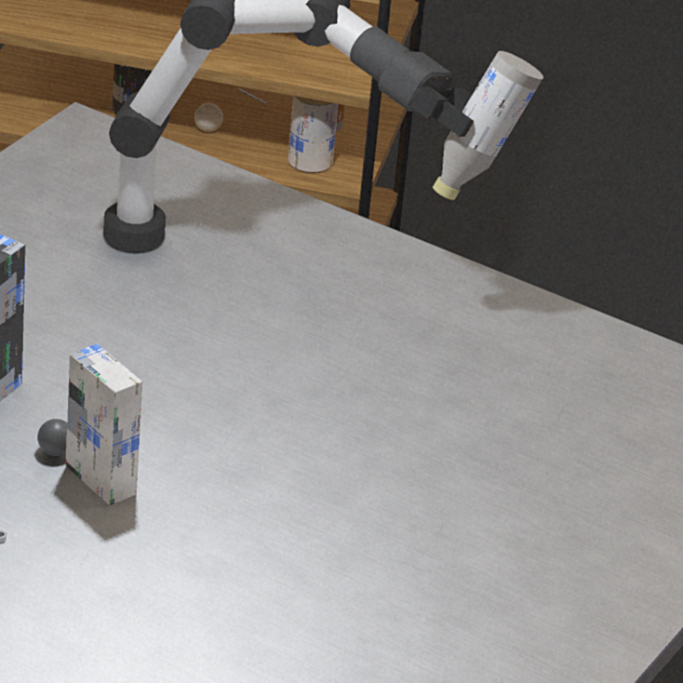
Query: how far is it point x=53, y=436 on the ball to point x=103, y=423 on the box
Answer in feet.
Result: About 0.4 feet
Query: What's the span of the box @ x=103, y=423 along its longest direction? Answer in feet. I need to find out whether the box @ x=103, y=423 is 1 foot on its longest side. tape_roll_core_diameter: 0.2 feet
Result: About 0.6 feet
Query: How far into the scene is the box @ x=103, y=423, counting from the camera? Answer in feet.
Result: About 10.7 feet
